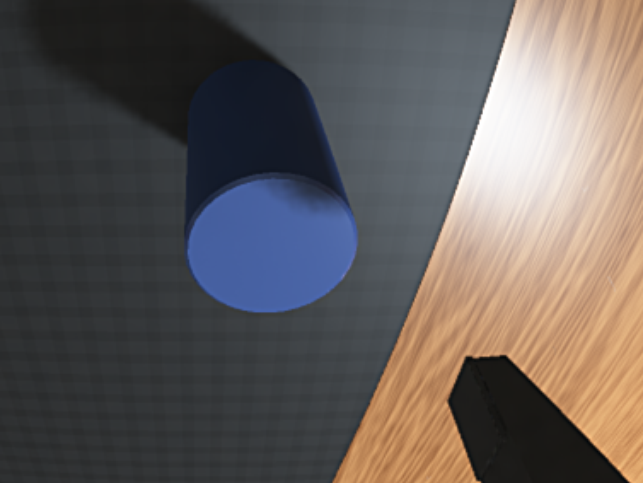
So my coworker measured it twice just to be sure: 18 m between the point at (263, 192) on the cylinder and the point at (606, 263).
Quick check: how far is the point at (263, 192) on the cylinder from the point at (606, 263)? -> That 18 m doesn't fit this picture. I'd estimate 17.6 cm.
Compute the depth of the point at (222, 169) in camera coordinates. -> Close to 13.8 cm.
